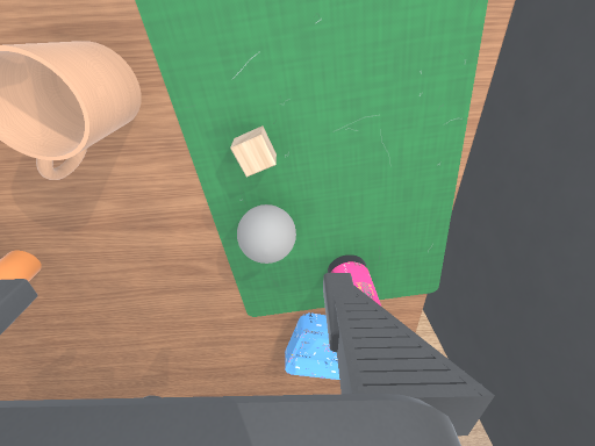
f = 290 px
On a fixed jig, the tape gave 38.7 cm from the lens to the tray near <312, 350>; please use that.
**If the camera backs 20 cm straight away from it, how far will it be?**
It works out to 58.7 cm.

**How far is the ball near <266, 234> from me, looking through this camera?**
It's 22.8 cm away.

